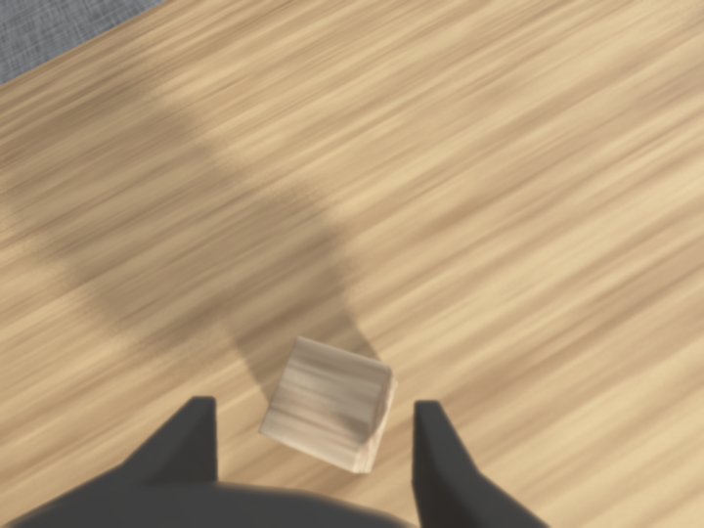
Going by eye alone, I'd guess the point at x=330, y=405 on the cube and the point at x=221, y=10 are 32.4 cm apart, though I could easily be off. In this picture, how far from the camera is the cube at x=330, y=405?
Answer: ~11.2 cm
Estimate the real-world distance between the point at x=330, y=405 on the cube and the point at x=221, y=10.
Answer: ~24.4 cm
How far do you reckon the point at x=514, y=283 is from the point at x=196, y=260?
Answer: ~12.4 cm
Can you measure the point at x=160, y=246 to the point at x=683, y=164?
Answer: ~20.5 cm
